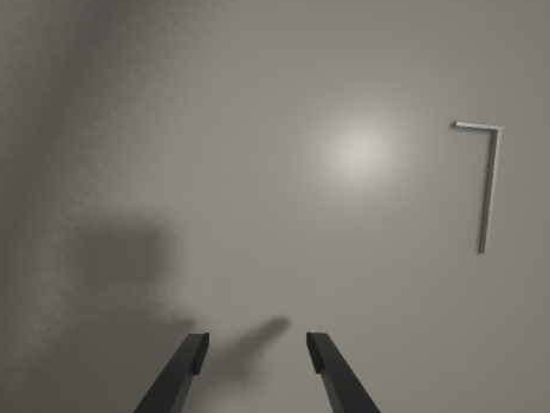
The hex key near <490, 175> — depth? Approx. 5.9 inches
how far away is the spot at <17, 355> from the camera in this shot Approx. 5.6 inches
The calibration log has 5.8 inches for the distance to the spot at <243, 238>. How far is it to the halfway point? 2.9 inches
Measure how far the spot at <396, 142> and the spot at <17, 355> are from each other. Approx. 9.4 inches
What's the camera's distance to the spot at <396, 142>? Approx. 5.9 inches
